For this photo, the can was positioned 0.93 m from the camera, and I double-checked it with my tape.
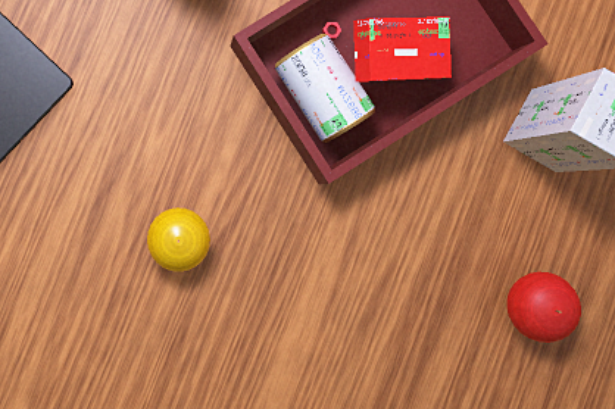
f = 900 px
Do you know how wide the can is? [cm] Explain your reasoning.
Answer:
Distance = 93.0 cm (from the question)
Endpoints: (299, 104), (351, 70)
Size in the image = √((351 - 299)² + (104 - 70)²) = 62 px
Real size = distance × size in the image / focal length = 93.0 × 62 / 900 = 6.4 cm
